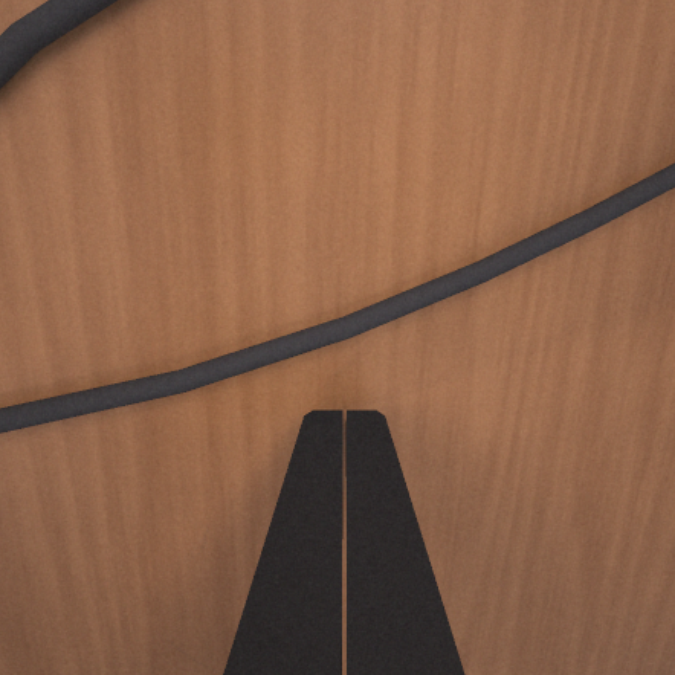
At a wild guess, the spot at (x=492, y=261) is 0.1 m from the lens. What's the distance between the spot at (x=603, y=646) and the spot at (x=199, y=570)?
Approximately 0.108 m.

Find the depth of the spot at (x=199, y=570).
Approximately 0.108 m.

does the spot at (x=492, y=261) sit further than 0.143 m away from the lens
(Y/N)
N.

